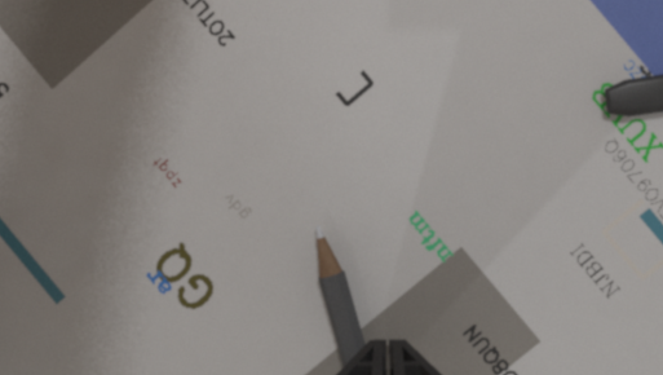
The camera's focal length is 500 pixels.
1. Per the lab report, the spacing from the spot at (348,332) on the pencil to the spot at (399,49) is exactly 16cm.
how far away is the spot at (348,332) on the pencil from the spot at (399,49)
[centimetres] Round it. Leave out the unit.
16
